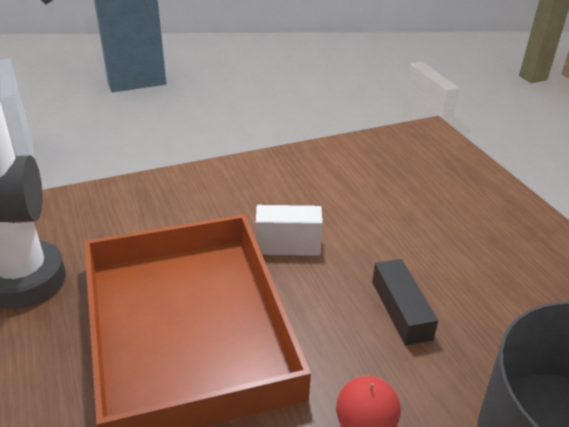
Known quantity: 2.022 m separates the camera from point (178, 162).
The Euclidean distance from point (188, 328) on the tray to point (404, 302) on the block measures 0.197 m.
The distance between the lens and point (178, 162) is 2.022 m.
